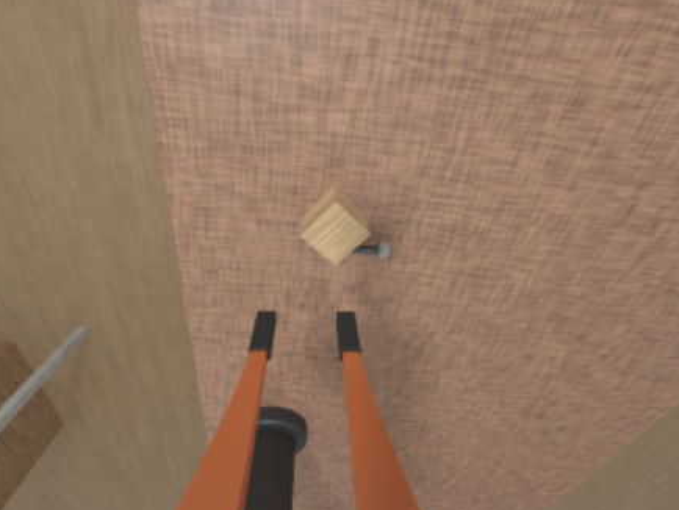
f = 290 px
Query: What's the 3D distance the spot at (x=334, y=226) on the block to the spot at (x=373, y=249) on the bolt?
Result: 5.4 centimeters
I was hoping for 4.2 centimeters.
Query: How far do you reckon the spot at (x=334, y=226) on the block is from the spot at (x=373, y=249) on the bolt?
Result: 5.4 centimeters
